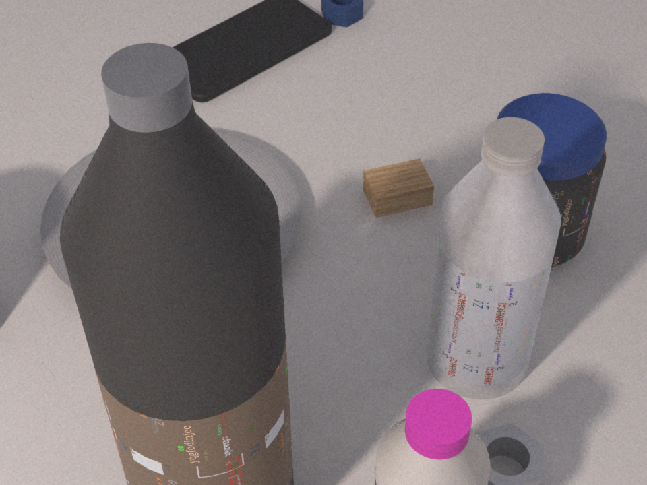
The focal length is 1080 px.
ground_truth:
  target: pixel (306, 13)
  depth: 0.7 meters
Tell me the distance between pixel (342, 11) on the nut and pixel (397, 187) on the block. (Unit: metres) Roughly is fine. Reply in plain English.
Taking depth into account, pixel (342, 11) on the nut and pixel (397, 187) on the block are 0.16 meters apart.

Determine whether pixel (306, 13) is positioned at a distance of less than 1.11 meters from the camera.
yes

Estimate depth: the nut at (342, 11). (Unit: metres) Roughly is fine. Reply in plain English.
The nut at (342, 11) is at a depth of 0.69 meters.

